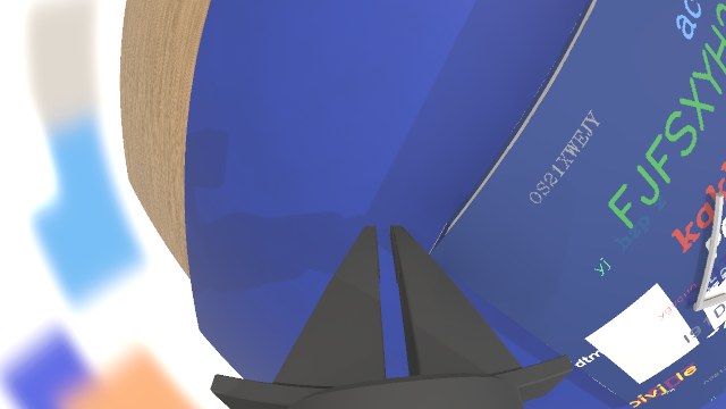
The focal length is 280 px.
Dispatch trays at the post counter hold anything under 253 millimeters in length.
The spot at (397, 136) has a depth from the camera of 131 millimeters.
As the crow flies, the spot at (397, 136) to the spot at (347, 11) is 70 millimeters.
